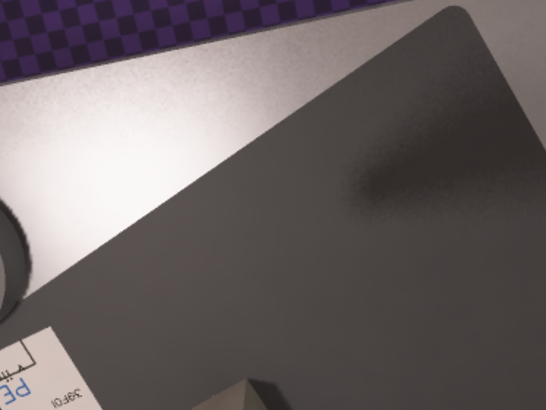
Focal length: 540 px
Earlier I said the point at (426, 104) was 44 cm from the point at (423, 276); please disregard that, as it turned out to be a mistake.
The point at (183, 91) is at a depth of 29.9 cm.
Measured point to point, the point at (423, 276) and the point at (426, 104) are 10 cm apart.
